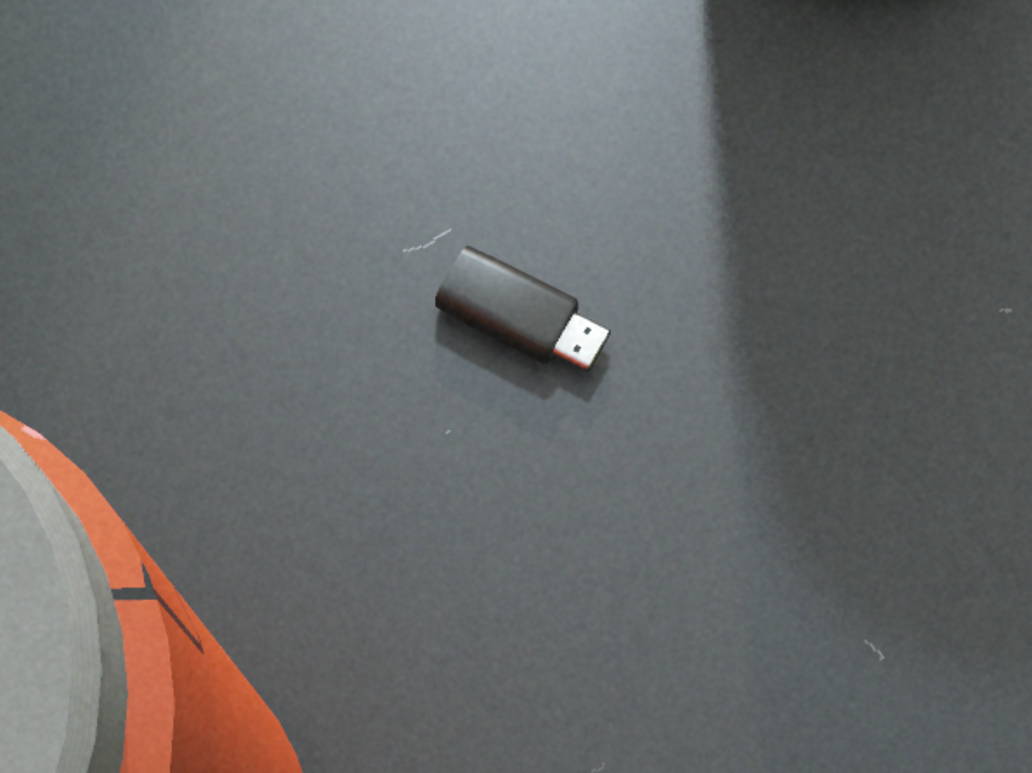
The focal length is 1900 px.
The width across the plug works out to 1.2 cm.
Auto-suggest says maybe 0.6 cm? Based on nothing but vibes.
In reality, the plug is 1.2 cm wide.
